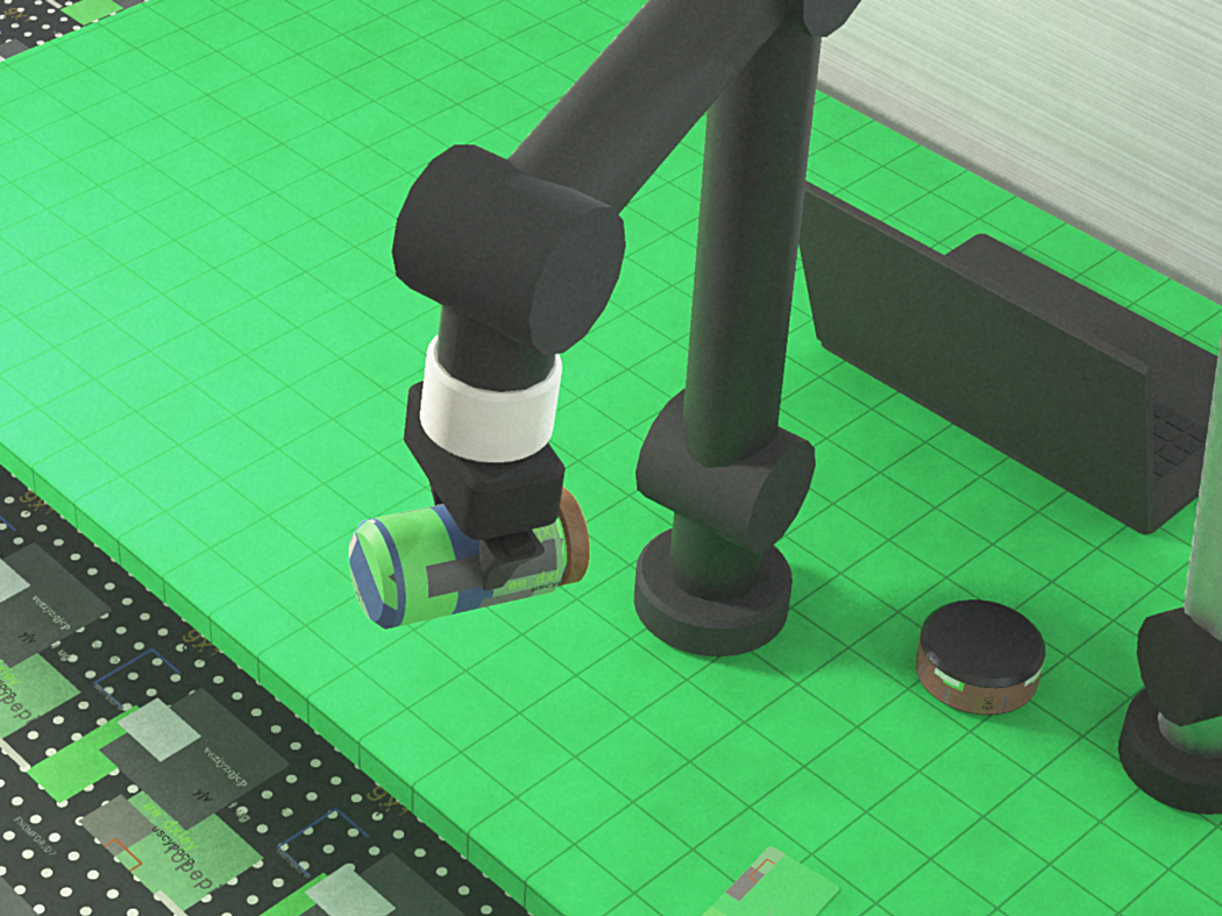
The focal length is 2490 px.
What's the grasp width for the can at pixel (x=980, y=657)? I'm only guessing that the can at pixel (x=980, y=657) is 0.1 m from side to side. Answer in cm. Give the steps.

Distance from the camera ≈ 168.6 cm
Edges: (918, 641), (1041, 672)
Apparent size = √((1041 - 918)² + (672 - 641)²) = 127 px
Real size = distance from the camera · apparent size / focal length = 168.6 · 127 / 2490 = 8.6 cm
